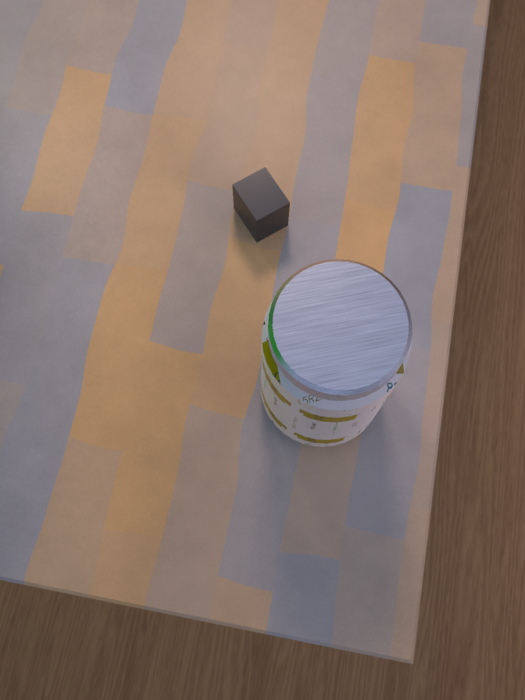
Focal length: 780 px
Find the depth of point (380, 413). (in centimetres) 47.8
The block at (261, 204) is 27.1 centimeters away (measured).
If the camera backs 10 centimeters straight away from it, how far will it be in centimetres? 37.1
